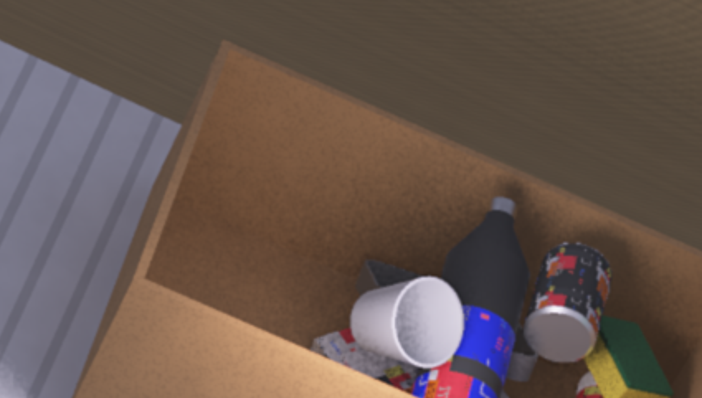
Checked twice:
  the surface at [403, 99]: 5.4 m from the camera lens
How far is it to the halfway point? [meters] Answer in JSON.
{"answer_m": 2.7}

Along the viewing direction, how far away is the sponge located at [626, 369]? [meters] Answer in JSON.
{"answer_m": 4.76}

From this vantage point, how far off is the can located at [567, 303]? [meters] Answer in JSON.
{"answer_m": 4.7}

